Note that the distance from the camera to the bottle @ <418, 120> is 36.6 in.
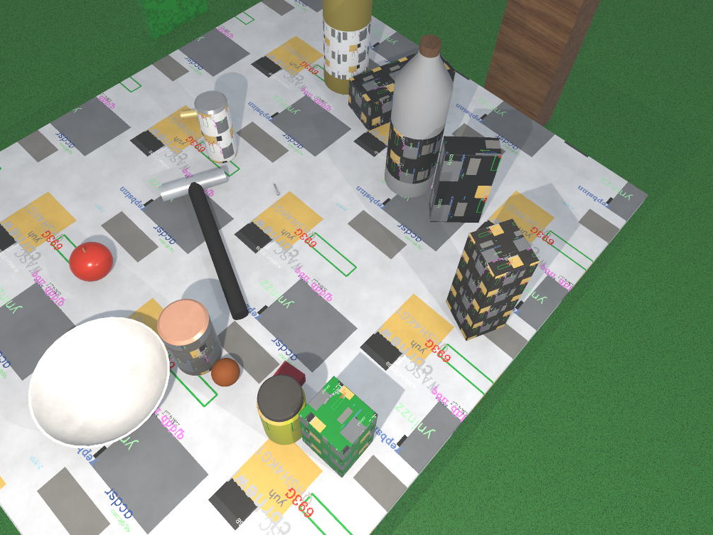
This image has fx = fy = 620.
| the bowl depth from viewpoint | 34.3 in |
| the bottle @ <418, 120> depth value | 36.6 in |
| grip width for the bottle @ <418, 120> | 3.2 in |
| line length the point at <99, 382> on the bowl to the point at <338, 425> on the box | 14.6 in |
